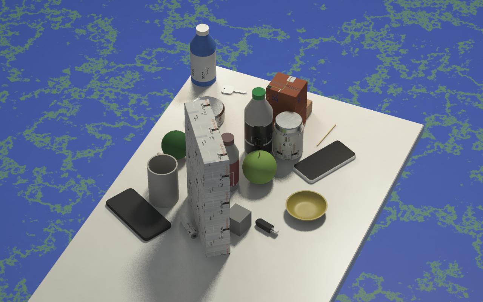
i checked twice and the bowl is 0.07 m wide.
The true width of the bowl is 0.07 m.
